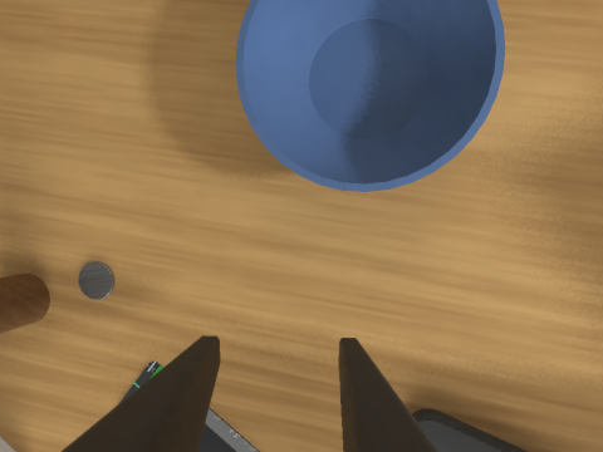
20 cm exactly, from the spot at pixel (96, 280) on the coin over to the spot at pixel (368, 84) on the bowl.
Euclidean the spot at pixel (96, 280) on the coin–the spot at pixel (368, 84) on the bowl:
20 cm
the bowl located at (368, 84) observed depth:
23.1 cm
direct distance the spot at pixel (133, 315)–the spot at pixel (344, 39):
20.4 cm
